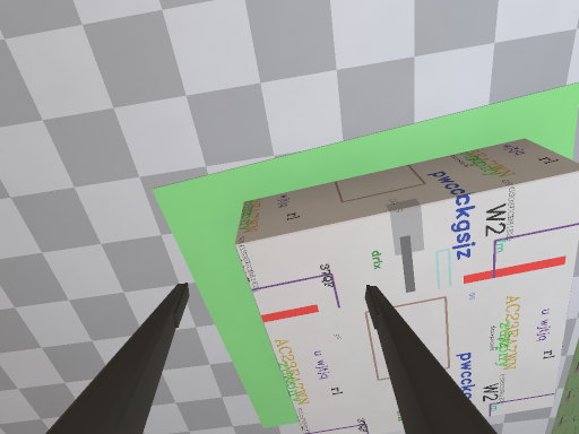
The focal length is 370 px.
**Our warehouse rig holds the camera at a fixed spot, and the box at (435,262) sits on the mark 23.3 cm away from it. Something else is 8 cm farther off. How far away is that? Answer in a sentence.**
It works out to 31.3 cm.

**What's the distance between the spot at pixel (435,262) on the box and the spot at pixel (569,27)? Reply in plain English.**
Straight-line distance, the spot at pixel (435,262) on the box to the spot at pixel (569,27): 17 cm.

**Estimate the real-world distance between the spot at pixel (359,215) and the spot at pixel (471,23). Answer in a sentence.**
Between the spot at pixel (359,215) and the spot at pixel (471,23), the distance is 14 cm.

